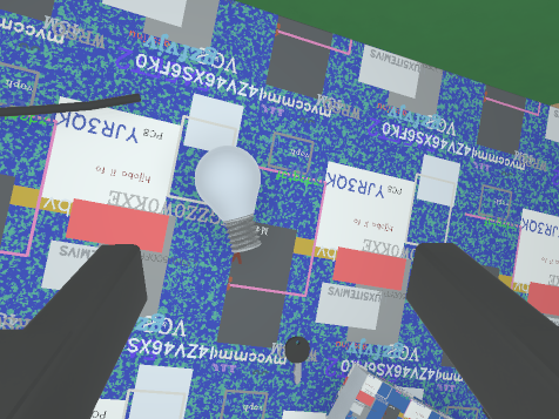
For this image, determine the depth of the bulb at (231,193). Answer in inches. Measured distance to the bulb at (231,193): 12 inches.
12 inches, going by the figure you gave.

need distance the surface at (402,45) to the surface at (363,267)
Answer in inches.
I get 39.8 inches.

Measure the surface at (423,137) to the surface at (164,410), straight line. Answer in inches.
Straight line: 17.9 inches.

